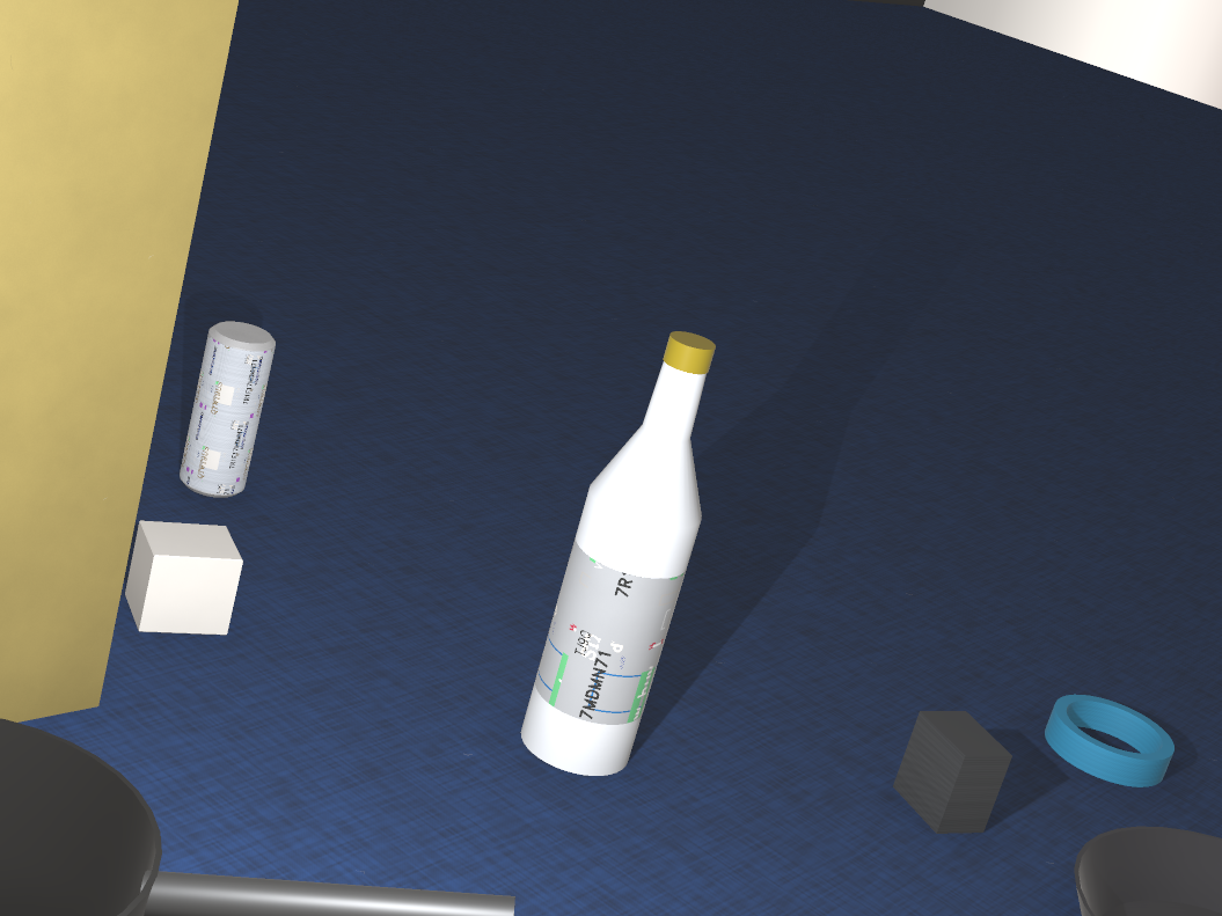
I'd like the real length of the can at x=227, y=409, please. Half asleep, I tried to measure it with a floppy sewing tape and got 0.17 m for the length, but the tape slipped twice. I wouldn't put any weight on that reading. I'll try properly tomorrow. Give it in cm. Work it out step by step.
Depth ≈ 158.5 cm
Edges: (208, 496), (245, 323)
Span in the image = √((245 − 208)² + (496 − 323)²) = 177 px
Focal length ≈ 2010 px
True span = depth × span in the image / focal length = 158.5 × 177 / 2010 = 14.0 cm
